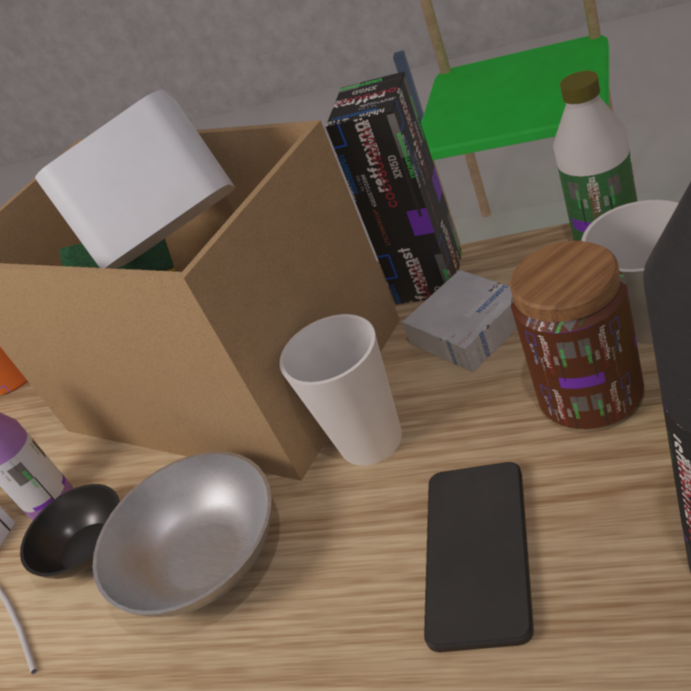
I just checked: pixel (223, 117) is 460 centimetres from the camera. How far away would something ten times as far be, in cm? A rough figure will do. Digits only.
4600
